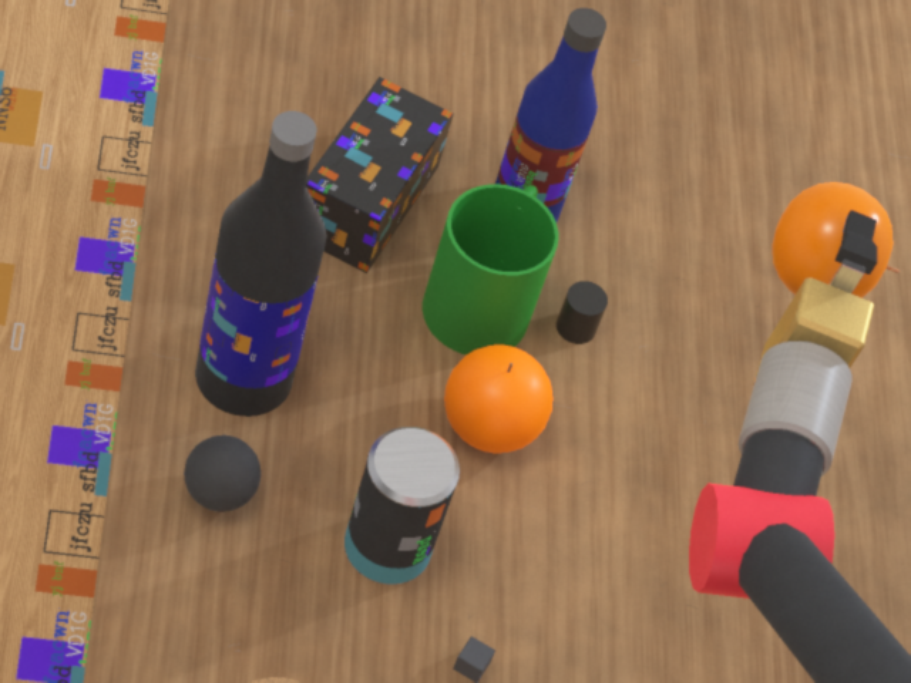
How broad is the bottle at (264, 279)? 0.07 m
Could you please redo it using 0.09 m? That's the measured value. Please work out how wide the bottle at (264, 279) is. 0.09 m
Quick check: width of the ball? 0.07 m
